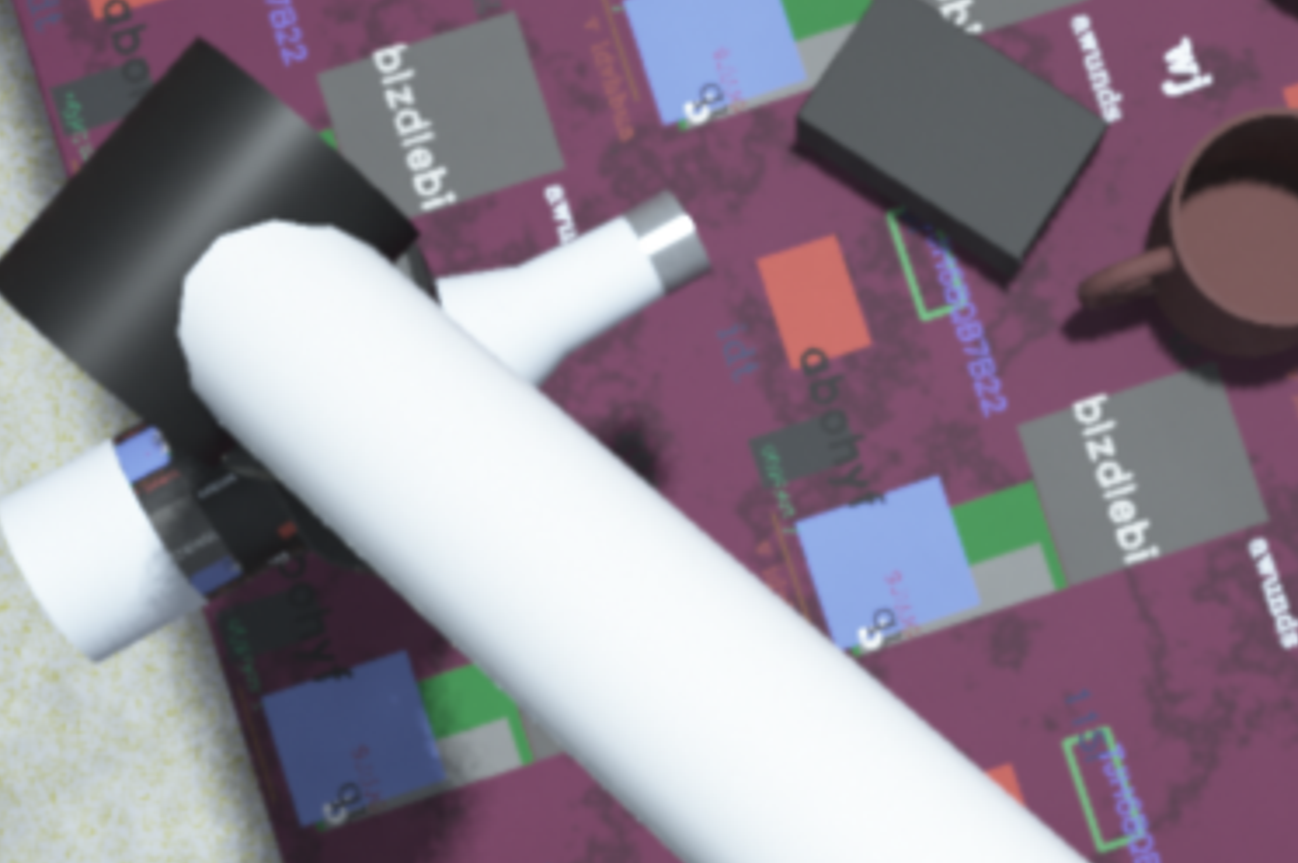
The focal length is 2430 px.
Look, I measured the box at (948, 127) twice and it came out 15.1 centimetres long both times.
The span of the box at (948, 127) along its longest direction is 15.1 centimetres.
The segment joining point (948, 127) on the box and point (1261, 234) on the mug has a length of 19.6 centimetres.
